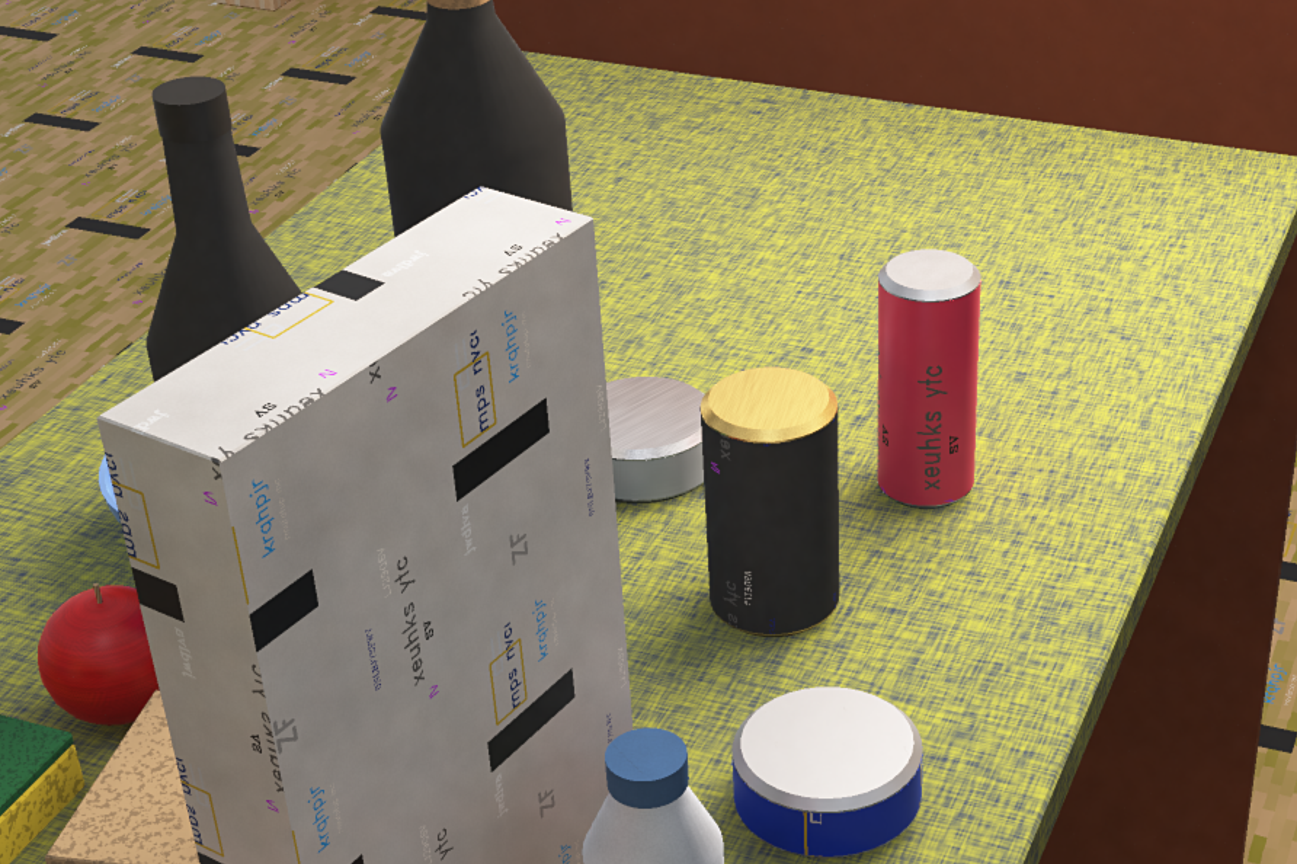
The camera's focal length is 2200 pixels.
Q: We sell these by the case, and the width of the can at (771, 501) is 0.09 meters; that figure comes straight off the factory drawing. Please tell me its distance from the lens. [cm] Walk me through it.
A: True span = 9.0 cm (given)
Edges: (706, 504), (838, 500)
Span in the image = √((838 − 706)² + (504 − 500)²) = 132 px
Depth = focal length × true span ÷ span in the image = 2200 × 9.0 ÷ 132 = 150.0 cm
